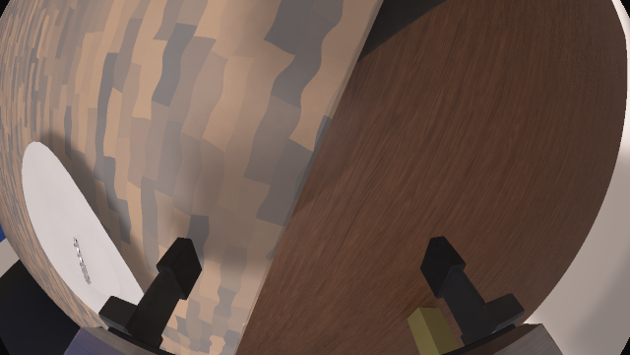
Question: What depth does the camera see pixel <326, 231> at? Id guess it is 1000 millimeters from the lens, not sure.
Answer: It's roughly 1008 millimeters from the lens.

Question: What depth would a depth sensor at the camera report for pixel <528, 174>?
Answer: Approximately 938 millimeters.

